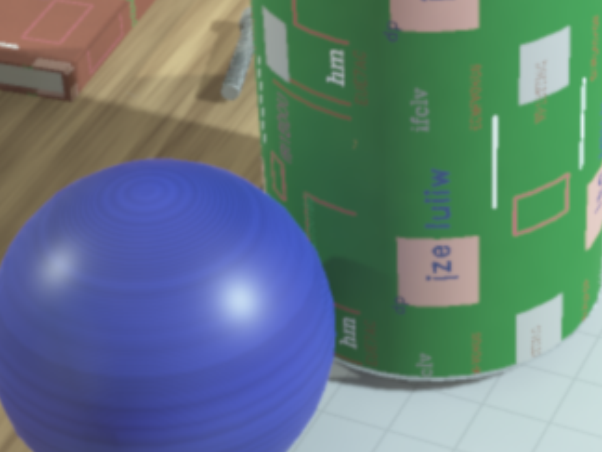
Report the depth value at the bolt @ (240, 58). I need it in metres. 0.536
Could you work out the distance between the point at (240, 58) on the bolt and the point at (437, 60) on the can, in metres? 0.154
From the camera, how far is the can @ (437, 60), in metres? 0.388
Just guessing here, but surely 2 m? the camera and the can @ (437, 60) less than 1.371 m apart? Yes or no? Yes
